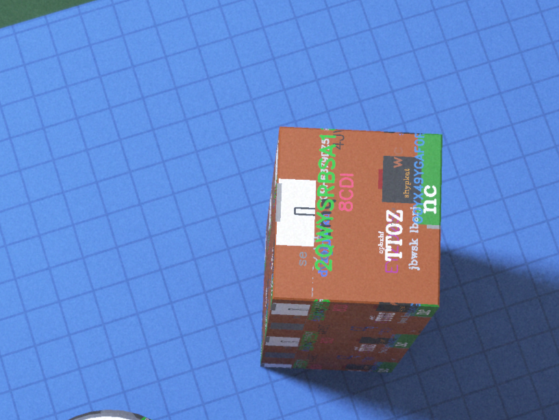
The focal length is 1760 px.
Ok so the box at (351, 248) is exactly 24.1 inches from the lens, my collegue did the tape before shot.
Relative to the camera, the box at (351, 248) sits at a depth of 24.1 inches.
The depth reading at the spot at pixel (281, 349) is 28.4 inches.
